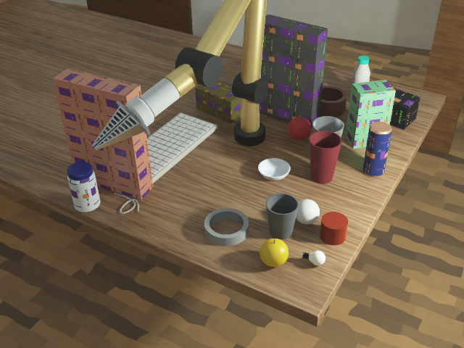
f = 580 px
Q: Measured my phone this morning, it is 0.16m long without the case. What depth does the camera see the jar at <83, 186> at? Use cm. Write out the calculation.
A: Real size ≈ 11.8 cm
Endpoints: (77, 162), (89, 211)
Apparent size = sqrt((89 - 77)^2 + (211 - 162)^2) = 50 px
Depth = focal length * real size / apparent size = 580 * 11.8 / 50 = 136.9 cm
